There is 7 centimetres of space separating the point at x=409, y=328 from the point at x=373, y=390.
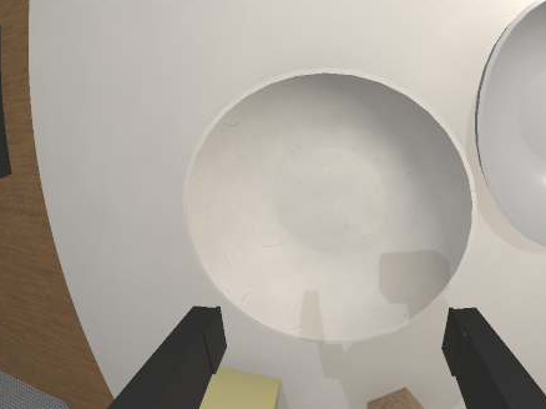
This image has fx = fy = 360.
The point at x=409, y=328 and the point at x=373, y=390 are 7 centimetres apart.
